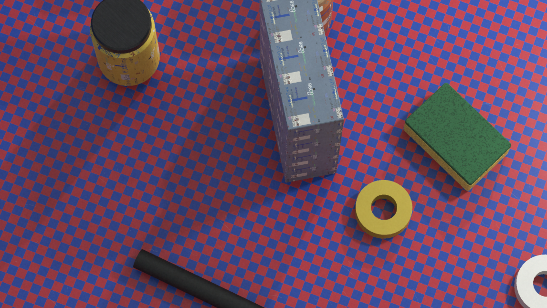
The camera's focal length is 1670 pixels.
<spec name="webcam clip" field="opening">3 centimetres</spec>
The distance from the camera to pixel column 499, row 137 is 204 centimetres.
